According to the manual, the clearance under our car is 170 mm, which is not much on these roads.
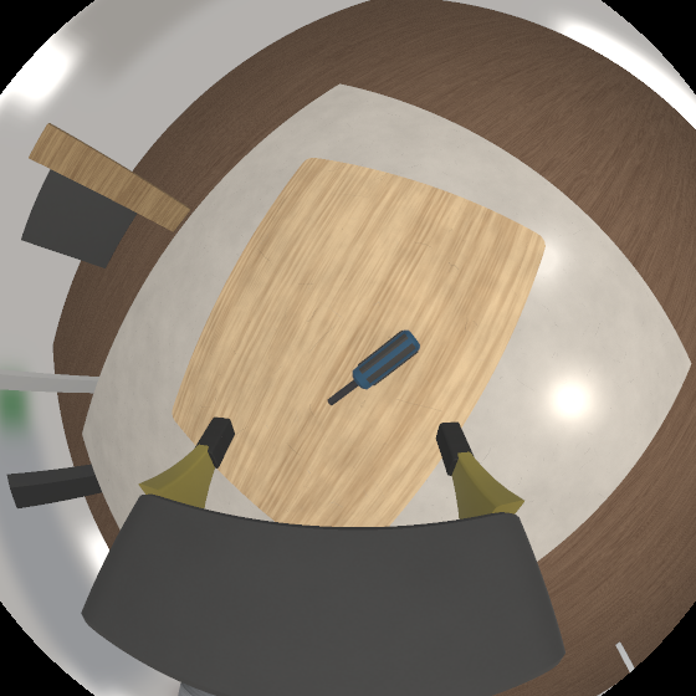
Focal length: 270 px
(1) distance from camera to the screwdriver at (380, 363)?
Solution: Approximately 233 mm.
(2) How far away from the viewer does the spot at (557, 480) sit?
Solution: Approximately 189 mm.
